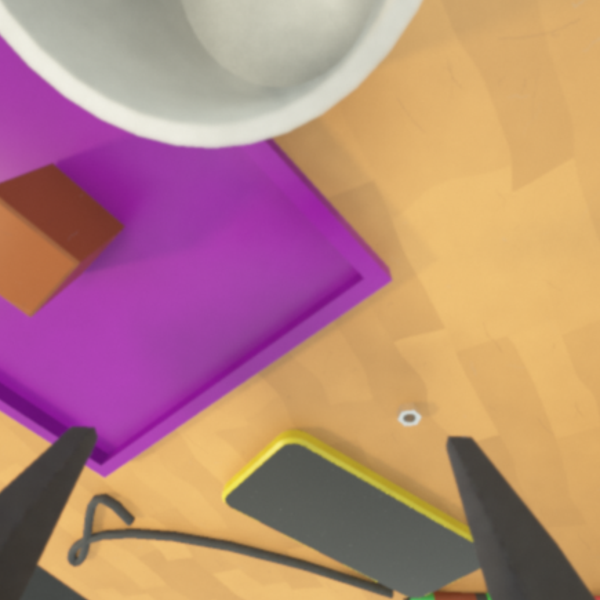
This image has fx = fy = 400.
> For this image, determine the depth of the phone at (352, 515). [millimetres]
238
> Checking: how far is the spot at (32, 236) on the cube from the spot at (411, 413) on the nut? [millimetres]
171
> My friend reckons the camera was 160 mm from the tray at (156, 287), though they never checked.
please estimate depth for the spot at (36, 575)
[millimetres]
1882
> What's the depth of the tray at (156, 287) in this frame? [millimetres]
173
